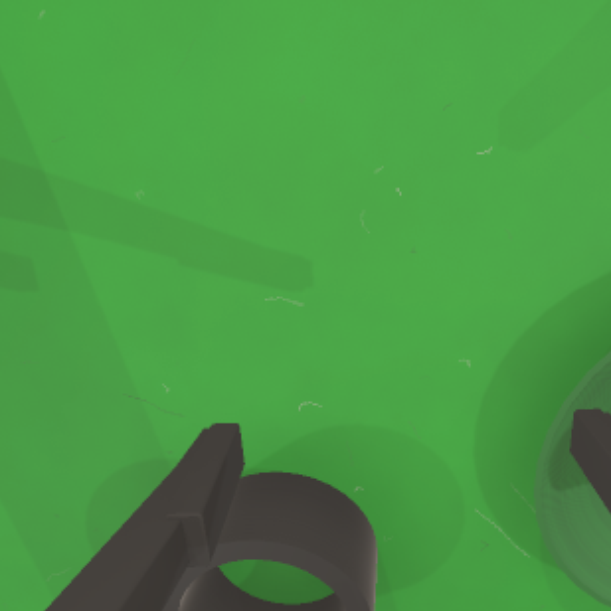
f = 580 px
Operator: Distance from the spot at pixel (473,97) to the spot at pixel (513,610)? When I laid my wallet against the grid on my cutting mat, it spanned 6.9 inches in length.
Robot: Roughly 9.9 inches
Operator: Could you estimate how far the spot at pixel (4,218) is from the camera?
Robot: Roughly 10.1 inches
